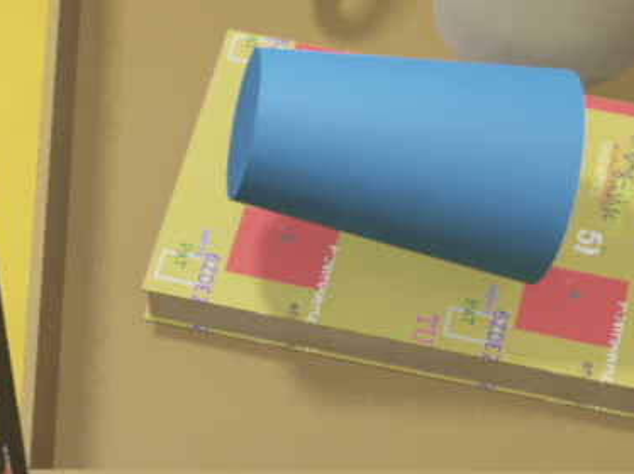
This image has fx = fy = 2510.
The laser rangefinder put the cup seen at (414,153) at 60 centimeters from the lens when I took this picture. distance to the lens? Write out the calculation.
Distance from the camera = 60.0 cm (as stated)
So the depth is 60.0 cm.
